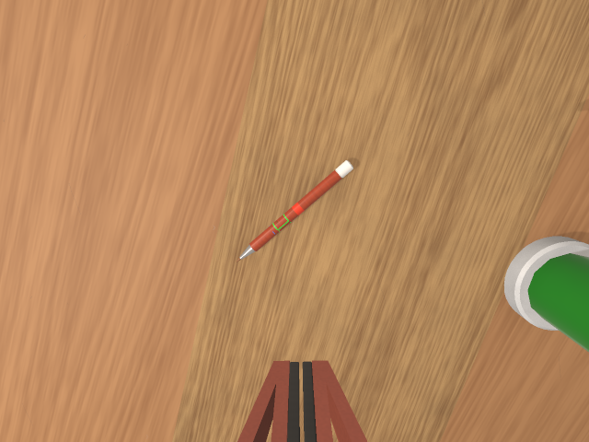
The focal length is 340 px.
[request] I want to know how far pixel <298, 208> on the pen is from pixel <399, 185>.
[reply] Roughly 97 millimeters
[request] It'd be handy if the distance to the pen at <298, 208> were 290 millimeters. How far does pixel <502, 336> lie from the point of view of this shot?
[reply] Roughly 354 millimeters
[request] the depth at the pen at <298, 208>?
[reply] Roughly 317 millimeters
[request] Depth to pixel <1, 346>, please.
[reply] Roughly 367 millimeters
